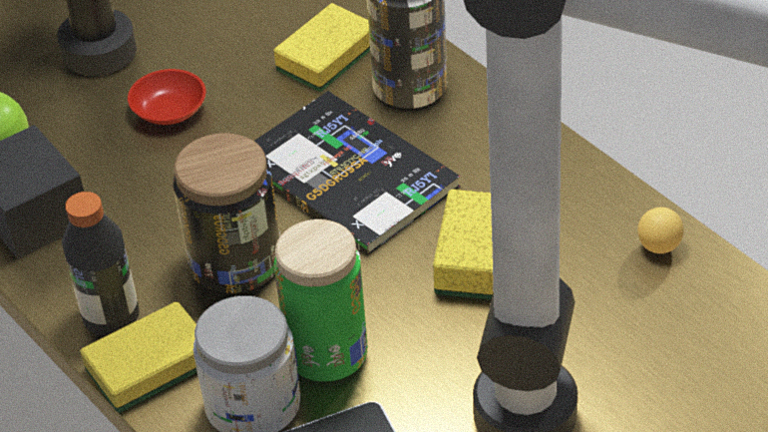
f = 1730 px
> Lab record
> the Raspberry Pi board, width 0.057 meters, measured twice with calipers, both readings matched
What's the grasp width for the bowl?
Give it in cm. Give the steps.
Distance ≈ 176.0 cm
Edge pixels: (128, 96), (203, 96)
Apparent span = 203 - 128 = 75 px
Real span = distance * apparent span / focal length = 176.0 * 75 / 1730 = 7.6 cm
